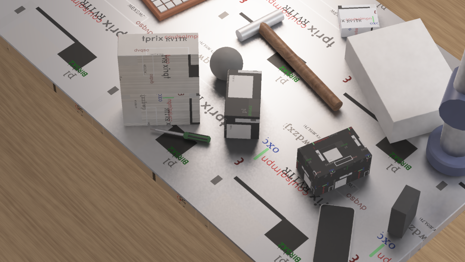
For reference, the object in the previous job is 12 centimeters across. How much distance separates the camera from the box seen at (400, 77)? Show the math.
True span ≈ 18.0 cm
Opposite edges: (365, 97), (442, 55)
Span in the image = √((442 - 365)² + (97 - 55)²) = 88 px
Focal length ≈ 1290 px
Distance = focal length · true span / span in the image = 1290 · 18.0 / 88 = 263.9 cm
